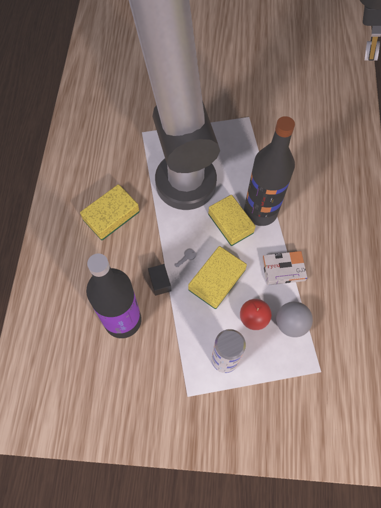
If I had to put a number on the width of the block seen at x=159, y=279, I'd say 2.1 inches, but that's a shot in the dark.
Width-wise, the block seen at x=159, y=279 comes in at 1.3 inches.
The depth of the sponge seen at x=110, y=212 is 41.3 inches.
